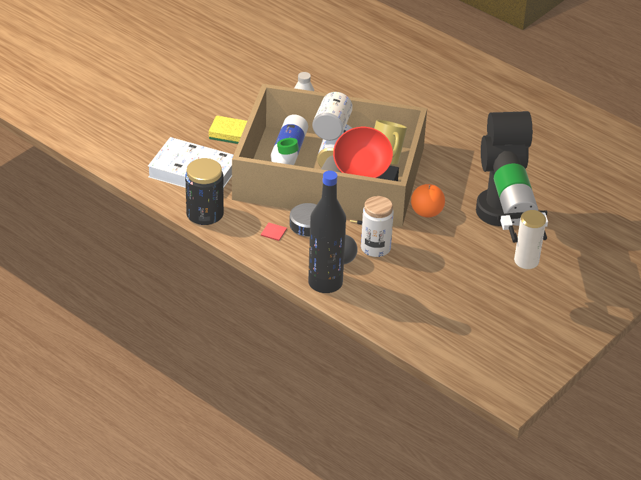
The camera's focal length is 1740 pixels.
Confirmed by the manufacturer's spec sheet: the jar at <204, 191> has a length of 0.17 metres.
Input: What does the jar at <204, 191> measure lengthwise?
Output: 0.17 metres
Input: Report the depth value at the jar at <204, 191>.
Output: 4.35 metres
